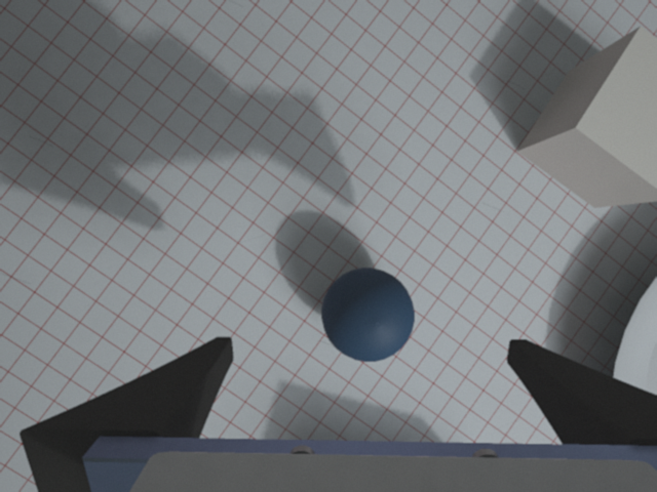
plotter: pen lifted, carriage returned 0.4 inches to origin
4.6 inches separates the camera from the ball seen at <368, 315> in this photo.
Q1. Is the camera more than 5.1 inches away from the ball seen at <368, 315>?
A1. nope

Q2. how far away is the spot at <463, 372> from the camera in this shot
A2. Depth: 6.2 inches.

